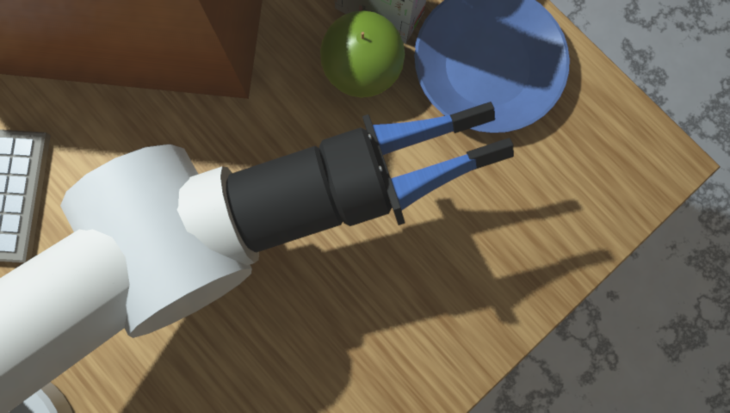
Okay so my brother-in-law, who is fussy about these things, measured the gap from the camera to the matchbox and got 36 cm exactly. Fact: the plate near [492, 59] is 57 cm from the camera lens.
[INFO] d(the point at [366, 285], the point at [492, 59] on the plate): 23 cm
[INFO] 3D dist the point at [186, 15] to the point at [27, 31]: 14 cm
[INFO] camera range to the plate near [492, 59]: 57 cm
